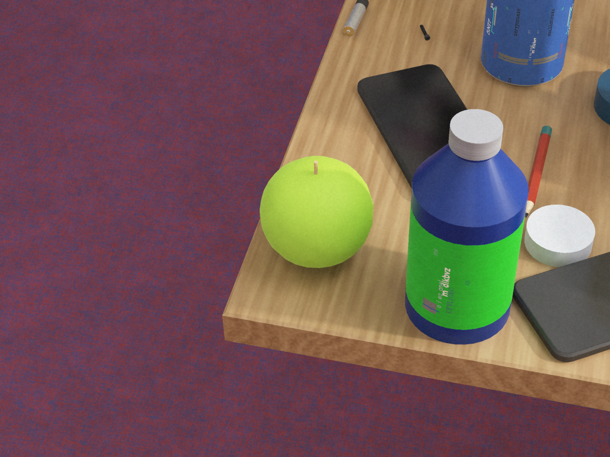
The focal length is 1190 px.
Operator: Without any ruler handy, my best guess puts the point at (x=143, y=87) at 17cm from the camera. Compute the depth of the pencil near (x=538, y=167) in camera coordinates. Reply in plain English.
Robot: I'd estimate 86.3cm.
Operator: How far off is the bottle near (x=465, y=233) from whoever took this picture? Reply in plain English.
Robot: The depth is 68.6cm.
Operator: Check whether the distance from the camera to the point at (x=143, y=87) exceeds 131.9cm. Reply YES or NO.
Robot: YES
